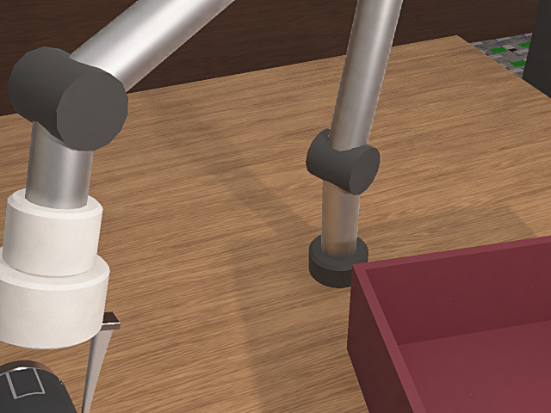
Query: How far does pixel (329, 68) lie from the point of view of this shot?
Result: About 1199 mm.
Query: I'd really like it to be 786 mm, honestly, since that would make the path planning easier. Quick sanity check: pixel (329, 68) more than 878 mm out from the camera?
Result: Yes.
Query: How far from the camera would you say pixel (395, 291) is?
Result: About 619 mm.
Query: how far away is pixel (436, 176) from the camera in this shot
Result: About 915 mm.
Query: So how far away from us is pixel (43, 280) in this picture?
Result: About 419 mm.
